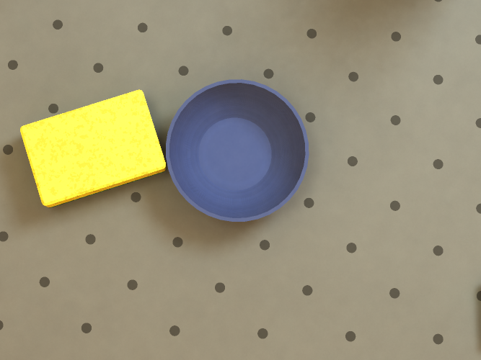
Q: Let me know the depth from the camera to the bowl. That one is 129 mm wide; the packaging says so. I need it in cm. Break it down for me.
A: Real span = 12.9 cm (your figure)
Edges: (166, 150), (308, 150)
Apparent span = 308 - 166 = 142 px
Focal length ≈ 1120 px
Depth = focal length · real span / apparent span = 1120 · 12.9 / 142 = 101.7 cm
